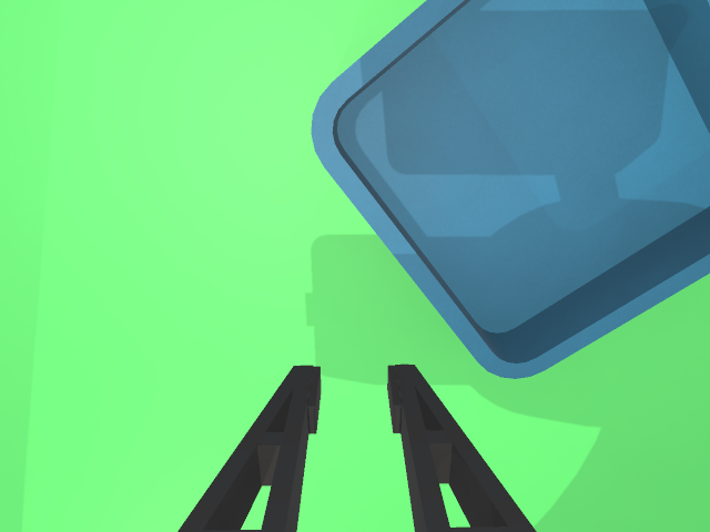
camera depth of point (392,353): 147 millimetres
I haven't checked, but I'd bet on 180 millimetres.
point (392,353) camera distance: 147 millimetres
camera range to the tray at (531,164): 122 millimetres
